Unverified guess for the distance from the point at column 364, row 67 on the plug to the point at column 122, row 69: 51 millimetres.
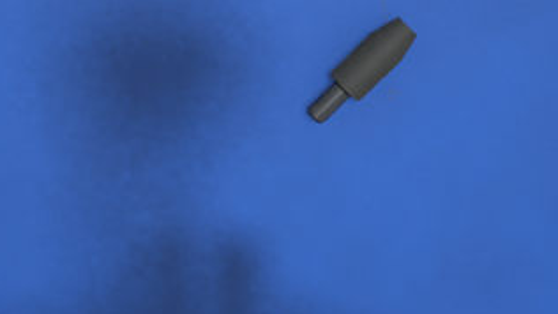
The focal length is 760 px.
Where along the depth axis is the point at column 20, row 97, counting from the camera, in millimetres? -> About 188 millimetres.
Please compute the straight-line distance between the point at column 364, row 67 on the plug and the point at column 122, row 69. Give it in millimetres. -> 60 millimetres or so.
